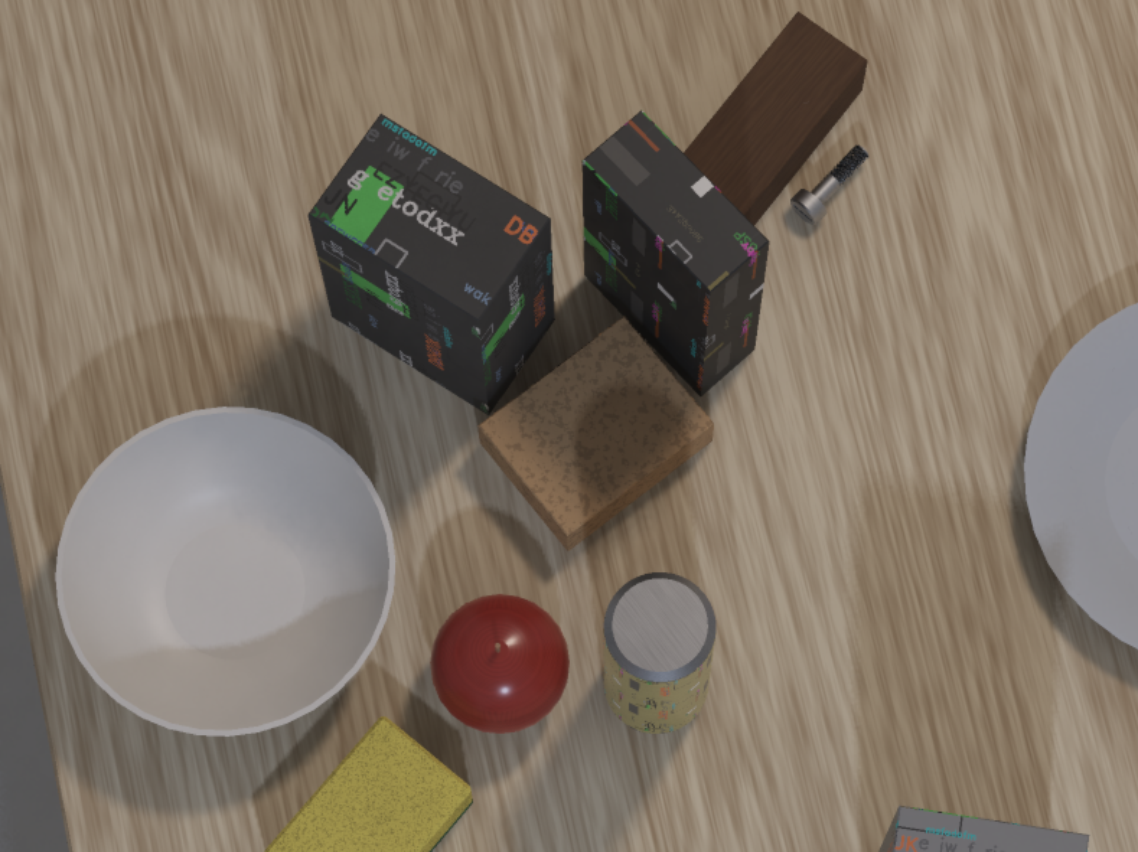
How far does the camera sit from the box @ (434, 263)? 5.7 feet
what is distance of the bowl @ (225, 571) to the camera 6 feet
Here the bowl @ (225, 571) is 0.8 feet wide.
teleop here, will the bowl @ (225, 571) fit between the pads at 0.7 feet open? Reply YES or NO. NO
